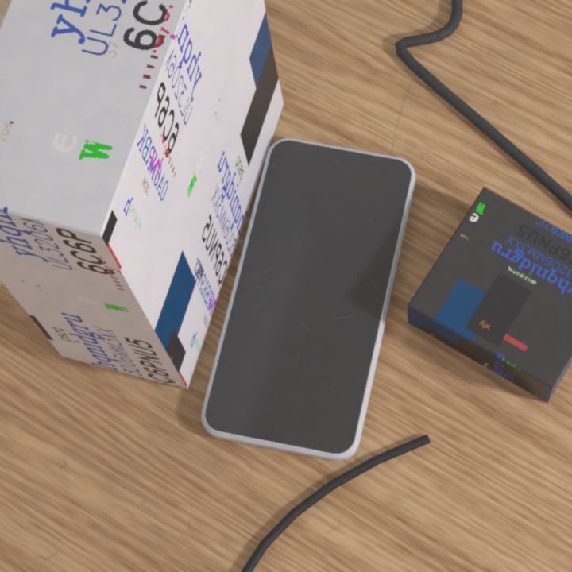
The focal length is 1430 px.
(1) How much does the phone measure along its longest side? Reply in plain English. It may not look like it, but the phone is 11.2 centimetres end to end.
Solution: It's 11.2 centimetres.
